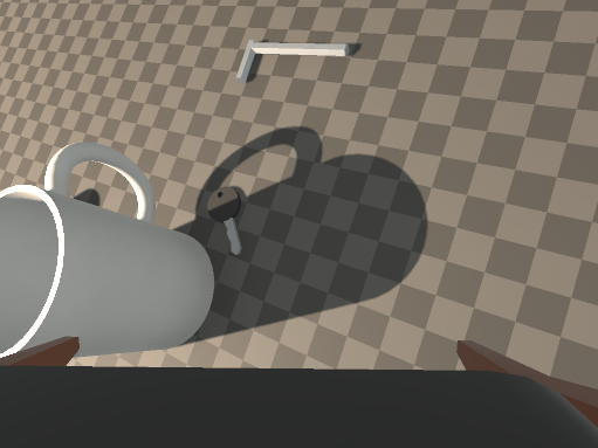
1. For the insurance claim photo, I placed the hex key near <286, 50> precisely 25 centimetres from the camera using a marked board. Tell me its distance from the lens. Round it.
That's given as 25 centimetres.
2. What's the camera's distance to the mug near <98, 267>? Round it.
The camera is 16 centimetres from the mug near <98, 267>.
